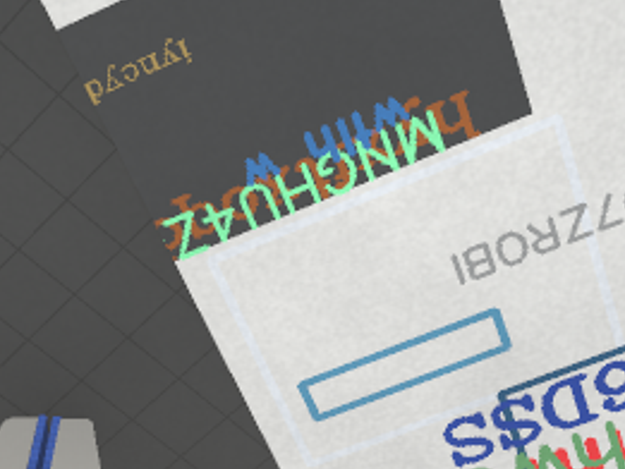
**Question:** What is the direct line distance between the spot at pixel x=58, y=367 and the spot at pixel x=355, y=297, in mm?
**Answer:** 36

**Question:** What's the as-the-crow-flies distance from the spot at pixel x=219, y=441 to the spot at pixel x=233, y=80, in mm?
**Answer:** 46

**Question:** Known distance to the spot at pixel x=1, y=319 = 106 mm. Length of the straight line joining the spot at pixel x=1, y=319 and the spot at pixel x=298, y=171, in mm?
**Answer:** 39

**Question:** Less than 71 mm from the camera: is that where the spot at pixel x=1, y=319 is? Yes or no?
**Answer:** no

